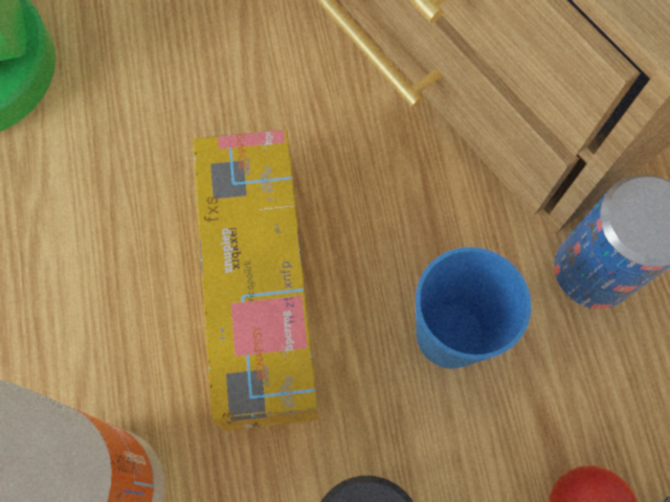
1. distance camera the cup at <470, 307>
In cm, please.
62cm
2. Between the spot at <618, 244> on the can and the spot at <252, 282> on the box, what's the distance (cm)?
25cm
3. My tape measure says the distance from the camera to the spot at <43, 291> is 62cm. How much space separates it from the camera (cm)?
62cm
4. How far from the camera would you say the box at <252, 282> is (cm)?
55cm
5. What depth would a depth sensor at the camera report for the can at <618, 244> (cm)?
51cm
